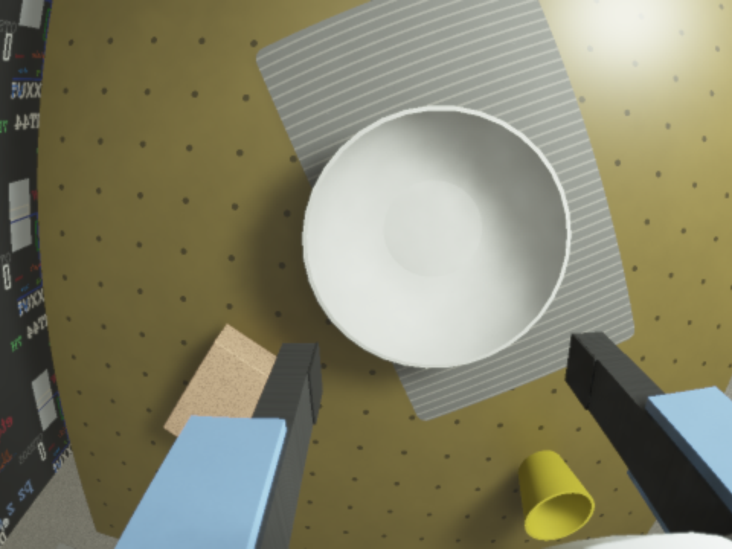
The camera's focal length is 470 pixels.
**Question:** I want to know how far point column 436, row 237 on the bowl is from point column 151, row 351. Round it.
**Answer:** 12 in

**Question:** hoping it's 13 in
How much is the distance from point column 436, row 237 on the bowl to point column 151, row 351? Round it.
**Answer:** 12 in

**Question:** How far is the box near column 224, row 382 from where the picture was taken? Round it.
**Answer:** 16 in

